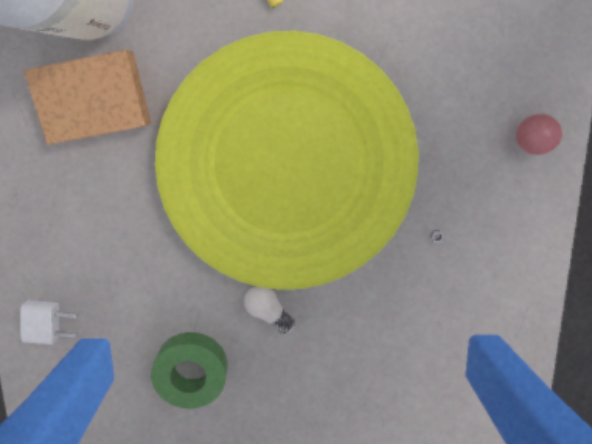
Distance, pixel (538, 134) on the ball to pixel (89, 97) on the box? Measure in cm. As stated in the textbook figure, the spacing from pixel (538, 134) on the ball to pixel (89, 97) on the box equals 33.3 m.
It looks closer to 33.3 cm, so I'd double-check that 33.3 m.
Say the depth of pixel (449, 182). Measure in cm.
38.5 cm
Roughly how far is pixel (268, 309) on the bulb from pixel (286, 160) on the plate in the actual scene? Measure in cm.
12.3 cm
